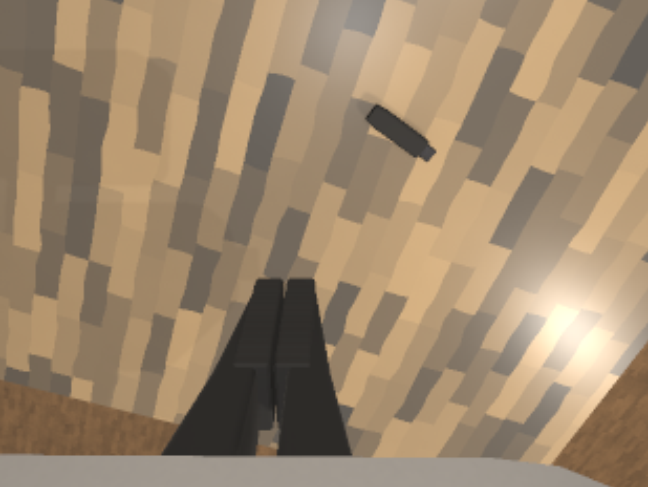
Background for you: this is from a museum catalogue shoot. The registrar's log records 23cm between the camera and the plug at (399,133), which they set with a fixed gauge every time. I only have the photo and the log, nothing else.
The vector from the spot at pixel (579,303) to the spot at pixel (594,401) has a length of 8cm.
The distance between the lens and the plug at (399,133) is 23cm.
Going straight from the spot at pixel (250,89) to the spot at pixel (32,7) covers 10cm.
